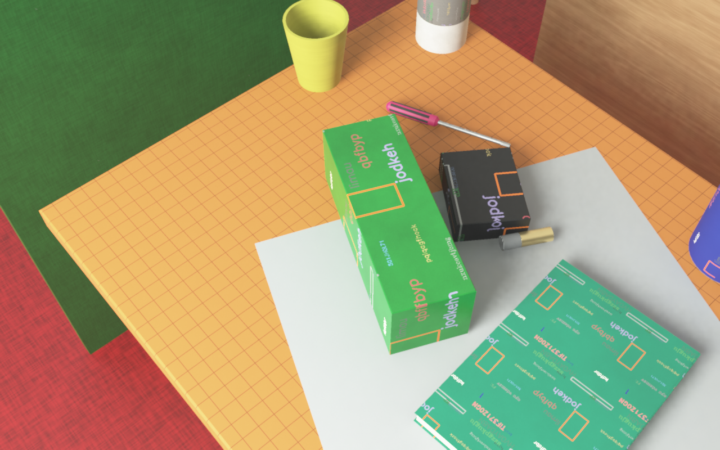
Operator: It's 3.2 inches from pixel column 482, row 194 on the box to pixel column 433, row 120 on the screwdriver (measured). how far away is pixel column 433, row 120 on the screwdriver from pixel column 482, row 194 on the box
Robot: 3.2 inches
